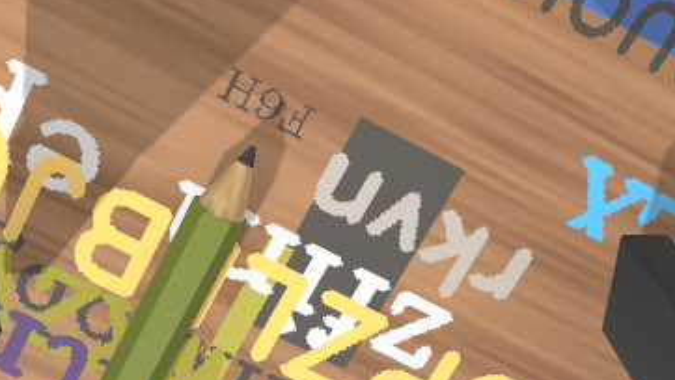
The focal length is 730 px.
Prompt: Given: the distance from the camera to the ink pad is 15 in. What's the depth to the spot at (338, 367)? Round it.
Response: 6 in.

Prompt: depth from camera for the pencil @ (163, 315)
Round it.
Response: 5 in.

